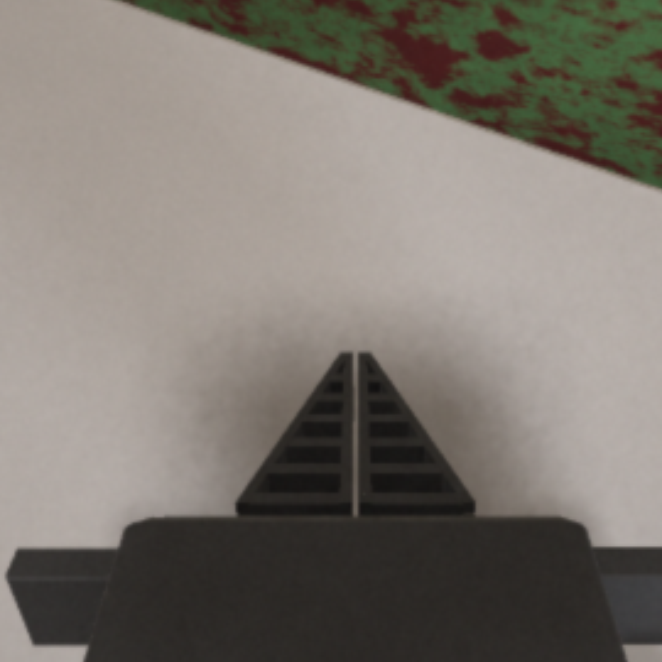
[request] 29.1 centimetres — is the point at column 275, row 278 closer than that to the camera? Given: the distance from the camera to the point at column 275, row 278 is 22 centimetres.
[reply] Yes.
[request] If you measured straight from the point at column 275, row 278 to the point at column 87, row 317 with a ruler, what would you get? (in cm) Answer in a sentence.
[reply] The straight-line distance between the point at column 275, row 278 and the point at column 87, row 317 is 5.5 centimetres.
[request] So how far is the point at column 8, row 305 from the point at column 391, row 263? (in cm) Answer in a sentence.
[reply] The 3D distance between the point at column 8, row 305 and the point at column 391, row 263 comes to 11.2 centimetres.
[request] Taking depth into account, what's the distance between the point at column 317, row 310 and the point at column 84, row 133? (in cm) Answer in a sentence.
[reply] A straight line from the point at column 317, row 310 to the point at column 84, row 133 would be 9 centimetres long.
